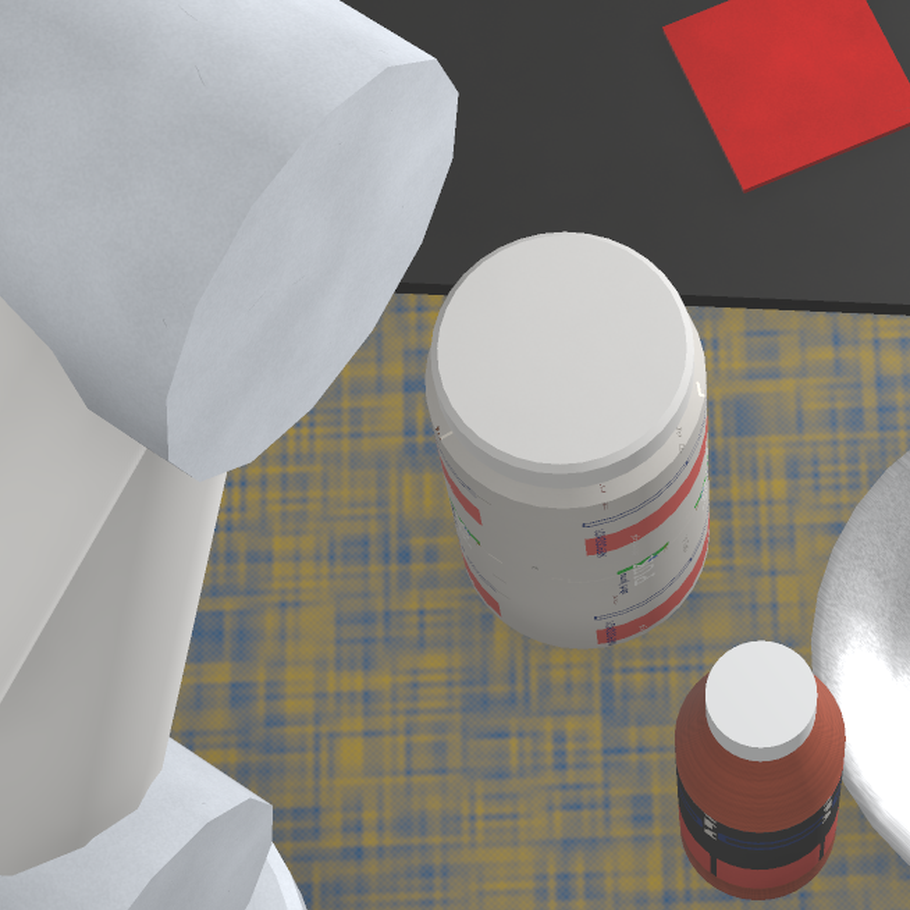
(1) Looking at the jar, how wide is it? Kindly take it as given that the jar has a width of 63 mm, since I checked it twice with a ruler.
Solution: 63 mm
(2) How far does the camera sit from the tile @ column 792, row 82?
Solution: 885 mm
